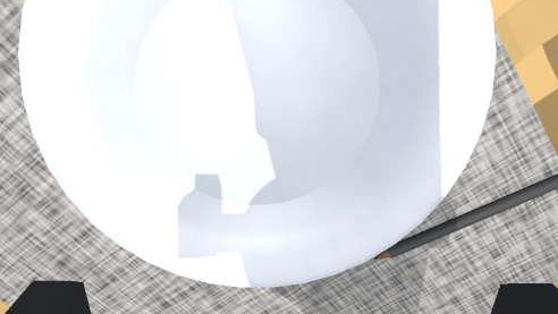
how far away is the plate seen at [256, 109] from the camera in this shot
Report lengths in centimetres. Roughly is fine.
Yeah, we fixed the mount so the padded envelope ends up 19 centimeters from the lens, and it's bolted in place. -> 21
